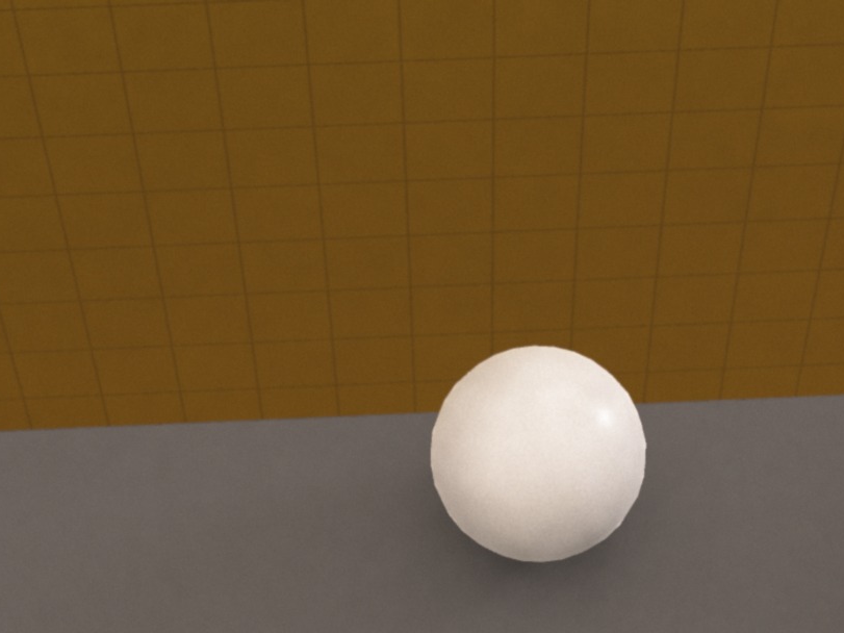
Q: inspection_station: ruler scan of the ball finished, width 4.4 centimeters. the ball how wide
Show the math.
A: Physical size = 4.4 cm (given)
No estimate is needed, so the answer is 4.4 cm.
